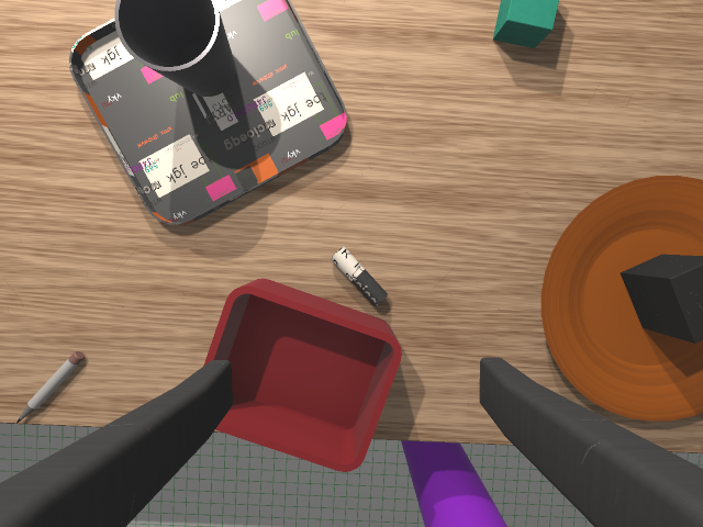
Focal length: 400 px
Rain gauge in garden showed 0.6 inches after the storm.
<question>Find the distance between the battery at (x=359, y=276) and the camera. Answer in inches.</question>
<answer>Approximately 15.2 inches</answer>
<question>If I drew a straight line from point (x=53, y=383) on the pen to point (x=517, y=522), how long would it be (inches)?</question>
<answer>Approximately 45.5 inches</answer>
